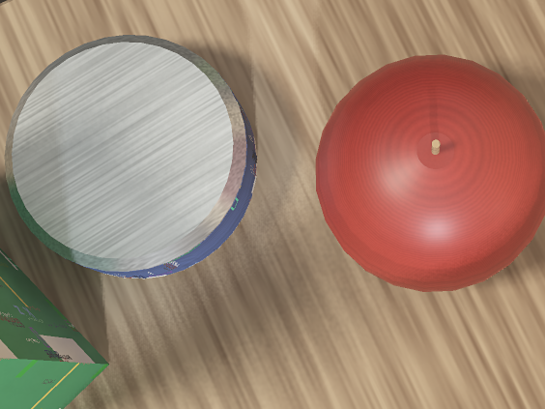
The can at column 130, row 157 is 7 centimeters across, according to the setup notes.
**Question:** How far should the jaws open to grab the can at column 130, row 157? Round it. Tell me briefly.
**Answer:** It's 7 centimeters, as stated.

